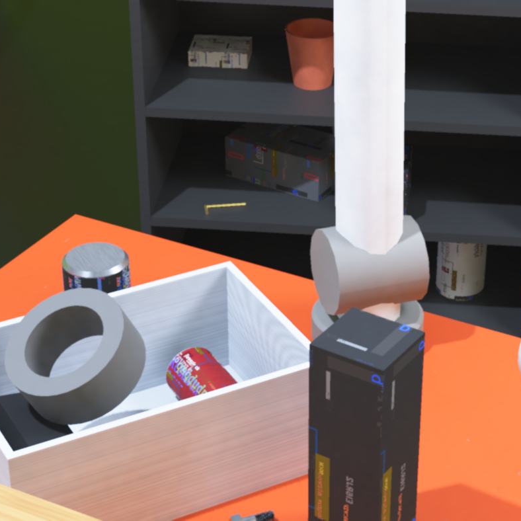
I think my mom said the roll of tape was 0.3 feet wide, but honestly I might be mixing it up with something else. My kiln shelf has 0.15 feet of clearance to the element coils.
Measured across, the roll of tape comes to 0.4 feet.
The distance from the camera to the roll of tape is 4.8 feet.
